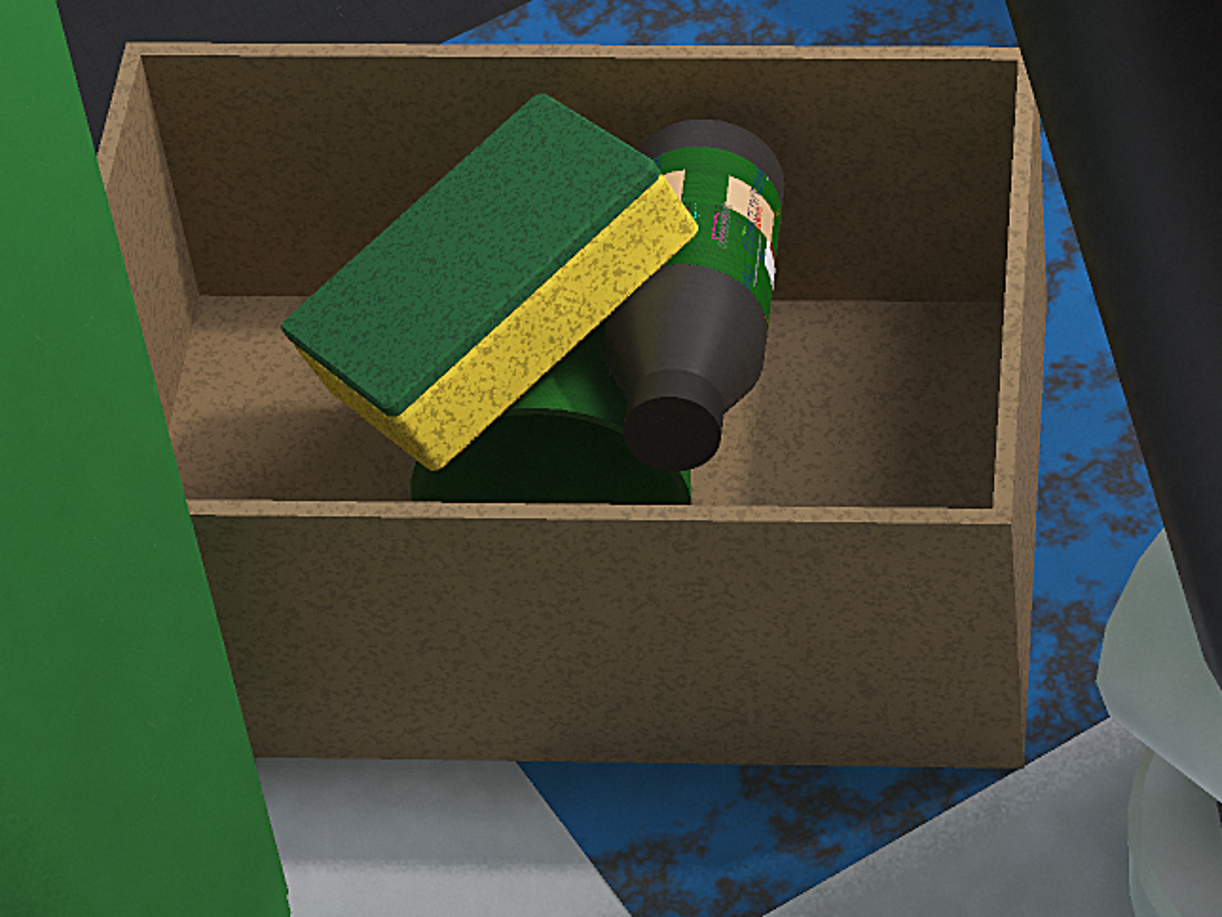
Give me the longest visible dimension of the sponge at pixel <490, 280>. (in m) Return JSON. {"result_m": 0.12}
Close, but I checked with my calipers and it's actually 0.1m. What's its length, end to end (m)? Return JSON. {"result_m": 0.1}
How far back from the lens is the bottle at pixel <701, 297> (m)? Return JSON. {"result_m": 1.16}
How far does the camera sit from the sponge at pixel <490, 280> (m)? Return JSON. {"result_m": 1.15}
